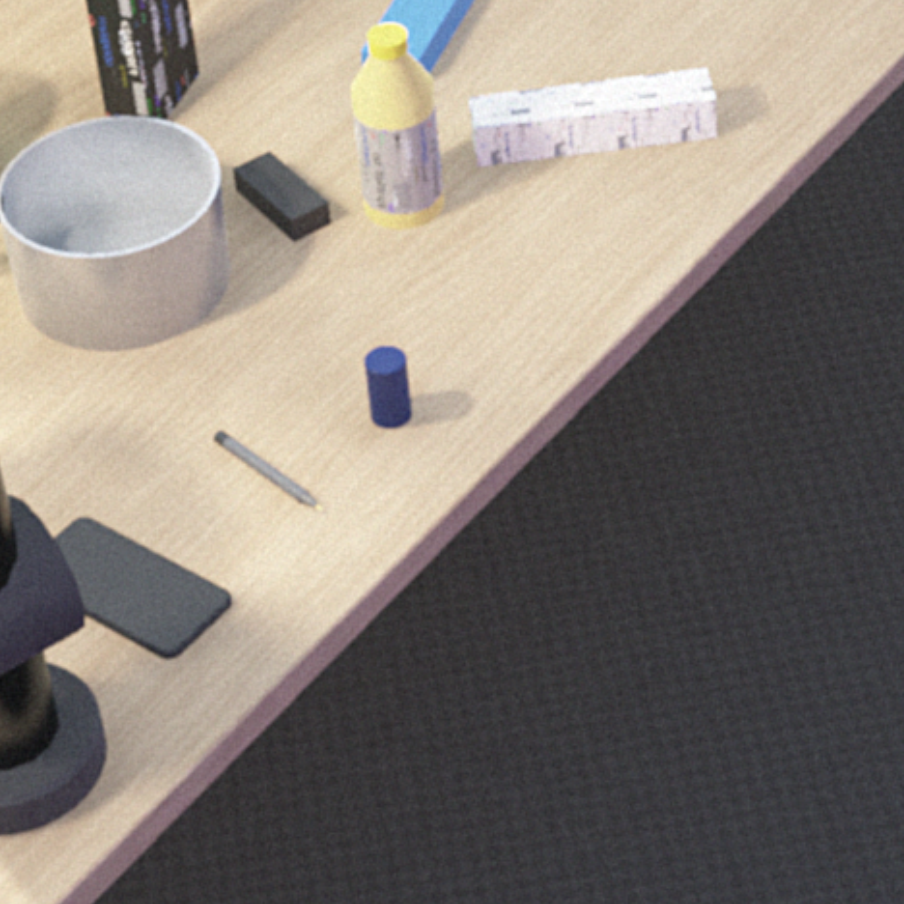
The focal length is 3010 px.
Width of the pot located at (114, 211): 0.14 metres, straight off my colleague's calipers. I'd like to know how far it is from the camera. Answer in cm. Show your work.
Physical span ≈ 14.0 cm (your figure)
Endpoints: (7, 246), (224, 222)
Apparent span = √((224 - 7)² + (246 - 222)²) = 218 px
Distance from the camera = focal length · physical span / apparent span = 3010 · 14.0 / 218 = 193.3 cm
